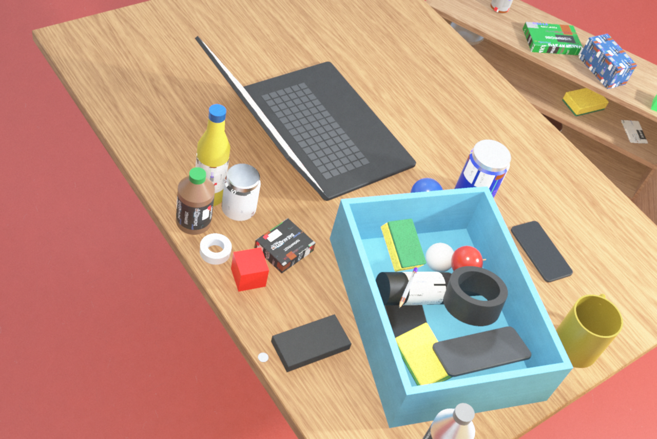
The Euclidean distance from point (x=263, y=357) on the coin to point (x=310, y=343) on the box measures 0.09 m.
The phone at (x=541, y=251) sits 1.72 m from the camera.
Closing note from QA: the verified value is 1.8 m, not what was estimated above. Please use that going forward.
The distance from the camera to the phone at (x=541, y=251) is 1.8 m.
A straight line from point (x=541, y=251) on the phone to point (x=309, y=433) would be 0.66 m long.
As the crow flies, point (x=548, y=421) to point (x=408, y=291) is 1.15 m.
